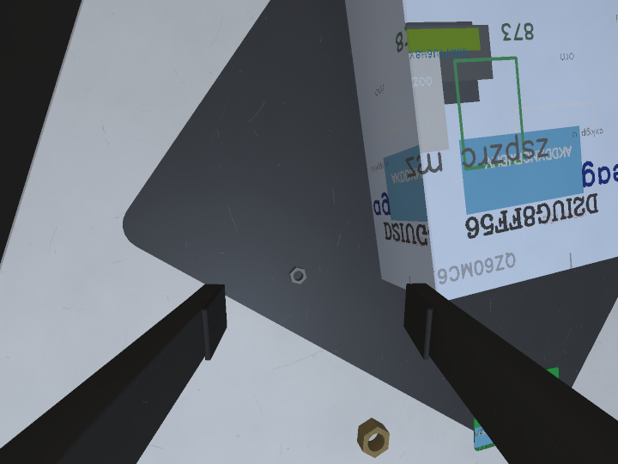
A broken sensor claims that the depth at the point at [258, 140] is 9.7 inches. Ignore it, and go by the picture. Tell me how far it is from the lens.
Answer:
7.5 inches
